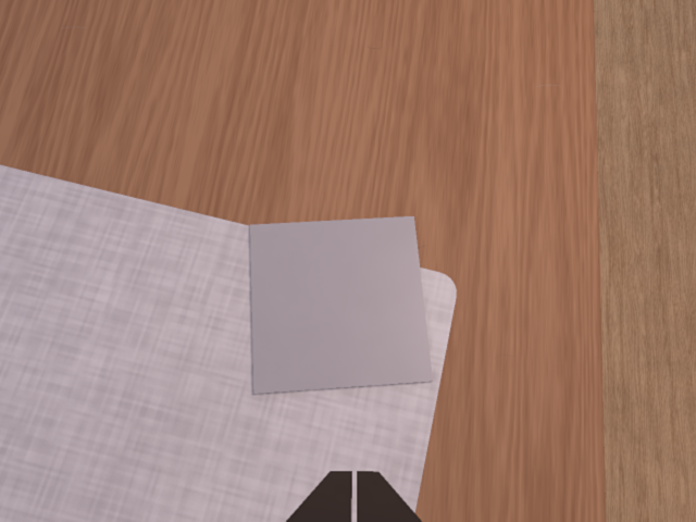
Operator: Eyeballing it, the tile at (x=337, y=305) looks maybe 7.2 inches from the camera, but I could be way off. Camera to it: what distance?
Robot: 13.6 inches
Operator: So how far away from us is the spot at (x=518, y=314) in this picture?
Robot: 13.8 inches
